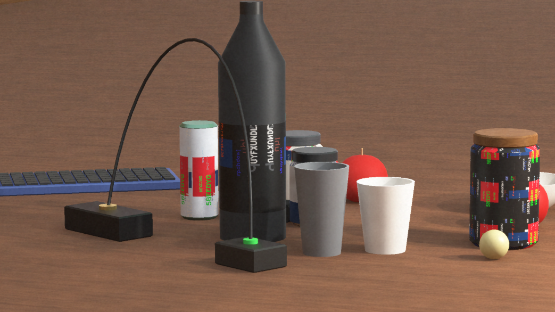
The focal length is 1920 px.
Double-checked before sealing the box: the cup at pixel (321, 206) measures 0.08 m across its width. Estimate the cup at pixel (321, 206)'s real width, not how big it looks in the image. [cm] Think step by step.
Physical size = 8.0 cm (as stated)
So the width is 8.0 cm.
